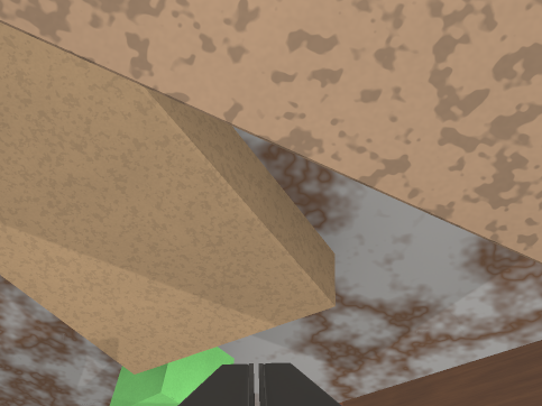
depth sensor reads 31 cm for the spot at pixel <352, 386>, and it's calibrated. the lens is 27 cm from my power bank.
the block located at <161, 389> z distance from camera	25.3 cm.
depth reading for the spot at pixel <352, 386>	31 cm.
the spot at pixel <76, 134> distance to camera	17.4 cm.
